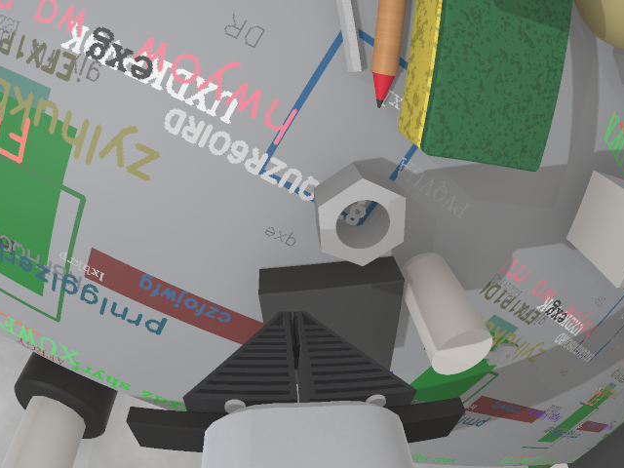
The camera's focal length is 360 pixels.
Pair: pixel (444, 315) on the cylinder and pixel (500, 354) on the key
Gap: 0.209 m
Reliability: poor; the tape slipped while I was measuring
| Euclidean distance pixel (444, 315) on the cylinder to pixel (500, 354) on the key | 0.144 m |
